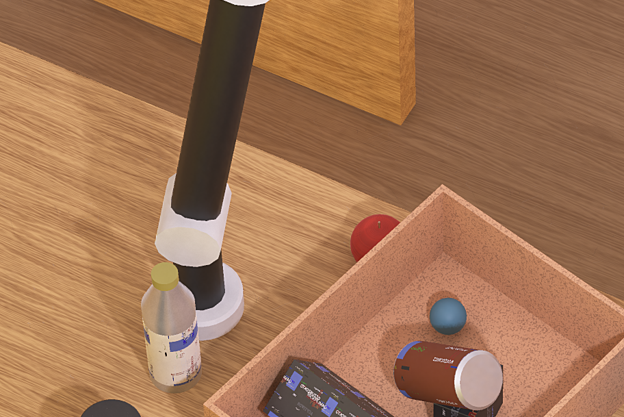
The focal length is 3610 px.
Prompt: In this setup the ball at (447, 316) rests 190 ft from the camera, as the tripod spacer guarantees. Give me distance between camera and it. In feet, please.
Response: About 13.5 ft, going by the photo. Is 190 ft a typo?

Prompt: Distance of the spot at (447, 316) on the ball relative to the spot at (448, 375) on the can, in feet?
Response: approximately 0.6 ft

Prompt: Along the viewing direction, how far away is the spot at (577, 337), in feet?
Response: approximately 13.5 ft

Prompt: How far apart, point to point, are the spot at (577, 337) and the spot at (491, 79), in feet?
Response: approximately 4.8 ft

